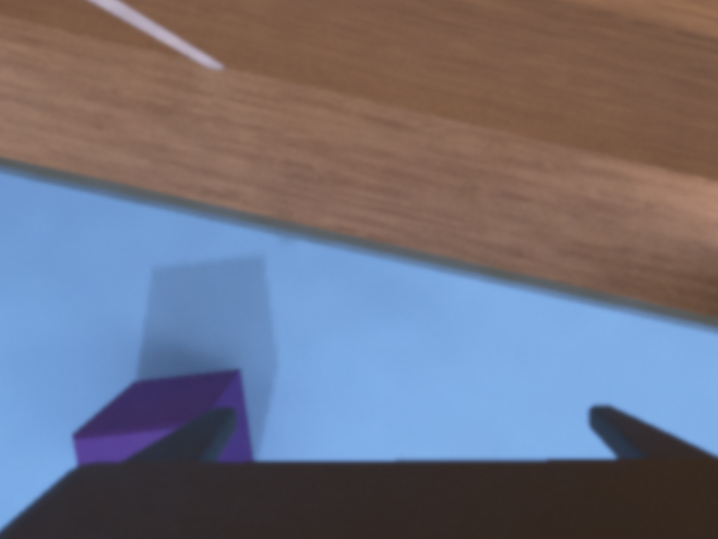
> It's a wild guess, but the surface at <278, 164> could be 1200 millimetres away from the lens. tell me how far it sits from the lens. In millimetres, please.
Approximately 1037 mm
